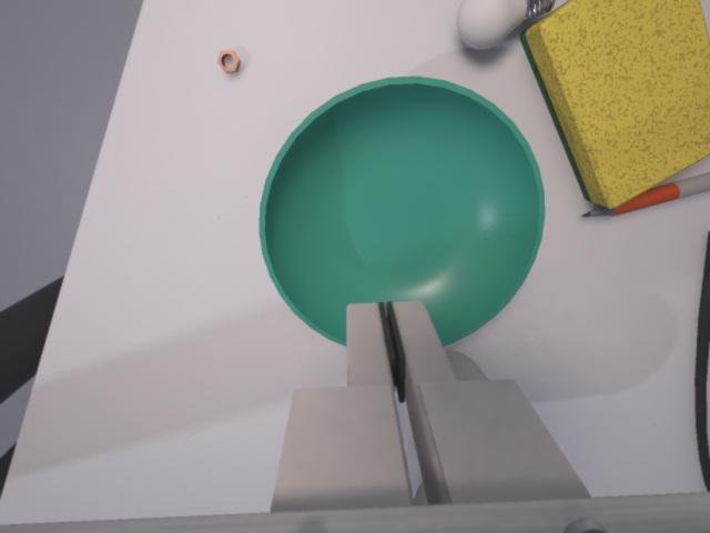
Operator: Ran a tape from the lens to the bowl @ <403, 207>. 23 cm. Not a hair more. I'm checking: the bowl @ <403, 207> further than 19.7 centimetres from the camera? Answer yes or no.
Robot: yes
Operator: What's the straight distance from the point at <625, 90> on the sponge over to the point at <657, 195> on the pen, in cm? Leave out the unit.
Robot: 7.4
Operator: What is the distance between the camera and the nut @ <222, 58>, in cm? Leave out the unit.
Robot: 19.8
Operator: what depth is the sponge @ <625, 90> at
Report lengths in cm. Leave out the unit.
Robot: 19
